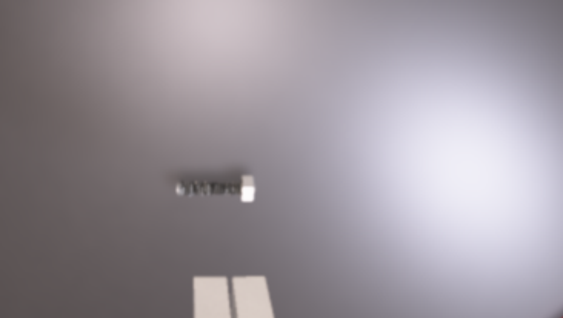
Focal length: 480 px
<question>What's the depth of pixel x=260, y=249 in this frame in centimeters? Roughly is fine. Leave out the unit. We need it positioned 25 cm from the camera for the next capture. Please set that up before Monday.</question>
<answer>20</answer>
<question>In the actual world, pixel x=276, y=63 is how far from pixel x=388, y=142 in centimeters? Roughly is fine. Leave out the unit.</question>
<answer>5</answer>
